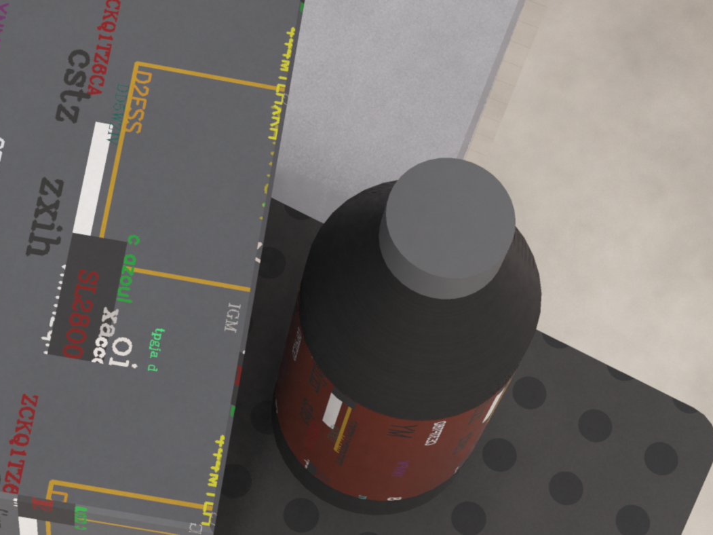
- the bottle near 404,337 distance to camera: 52 cm.
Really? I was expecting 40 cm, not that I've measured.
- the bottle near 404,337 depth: 52 cm.
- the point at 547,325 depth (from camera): 156 cm.
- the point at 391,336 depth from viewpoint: 52 cm.
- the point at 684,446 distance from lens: 64 cm.
